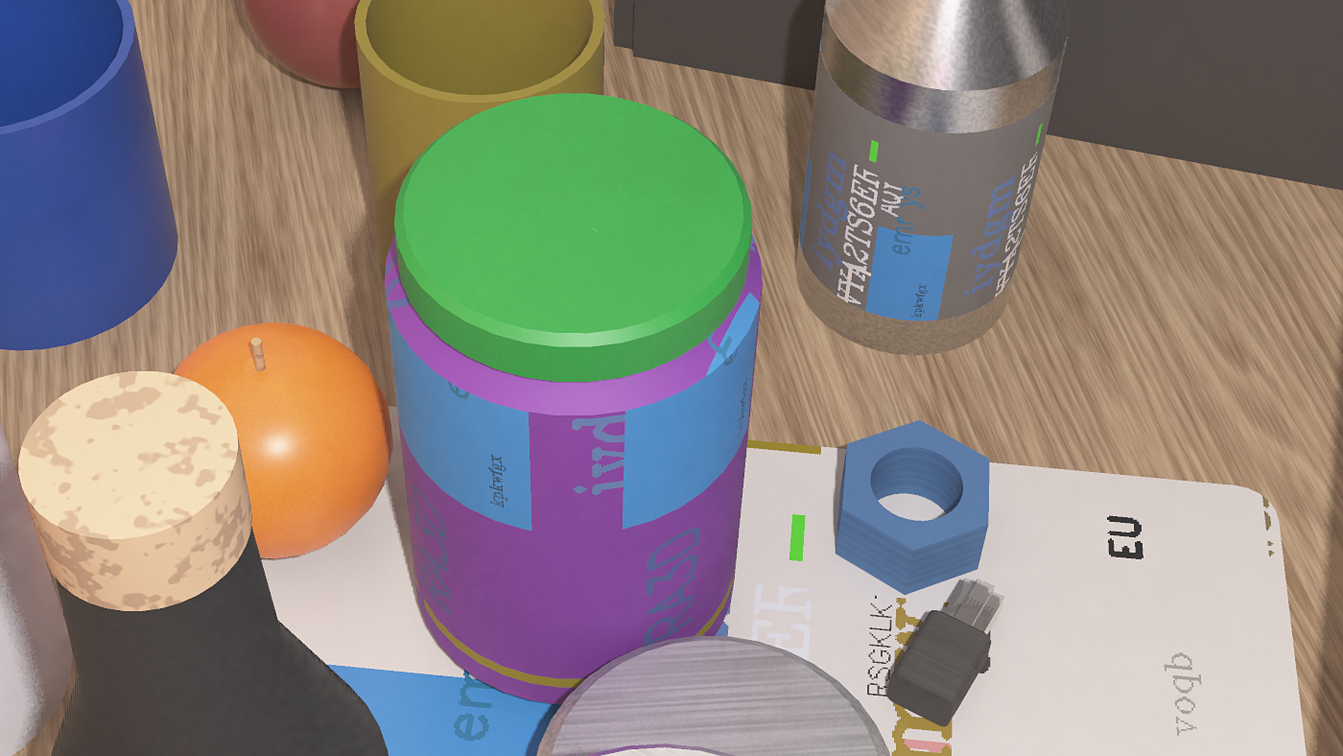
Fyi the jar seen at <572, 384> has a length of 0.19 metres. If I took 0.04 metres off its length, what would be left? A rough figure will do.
That would be 0.15 metres.
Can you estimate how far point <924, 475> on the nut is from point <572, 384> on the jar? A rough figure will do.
0.22 metres
